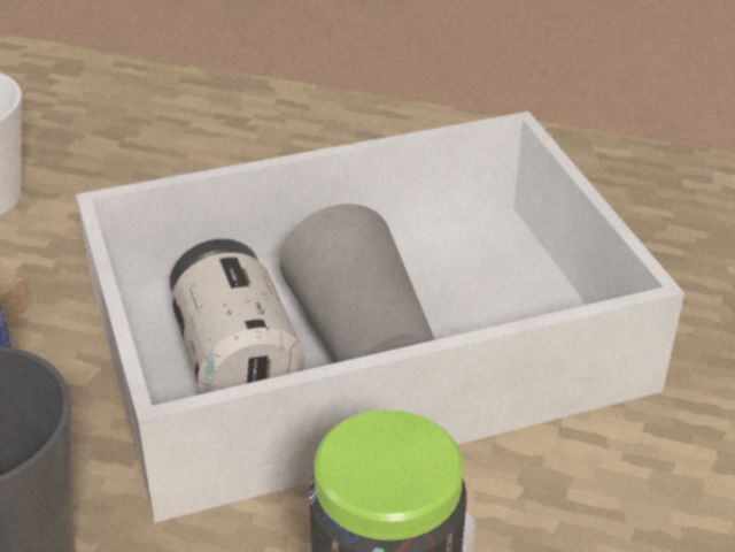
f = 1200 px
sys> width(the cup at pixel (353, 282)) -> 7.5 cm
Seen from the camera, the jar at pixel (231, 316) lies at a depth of 75.6 cm.
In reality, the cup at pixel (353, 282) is 7.5 cm wide.
